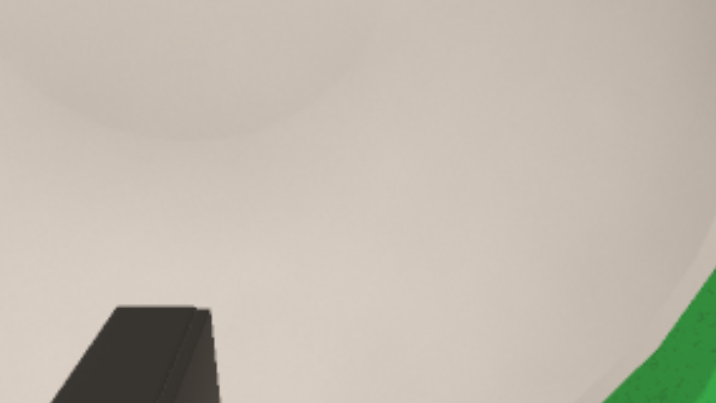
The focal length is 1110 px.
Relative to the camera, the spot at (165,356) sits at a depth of 11 cm.
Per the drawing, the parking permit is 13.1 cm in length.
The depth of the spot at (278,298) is 18.7 cm.
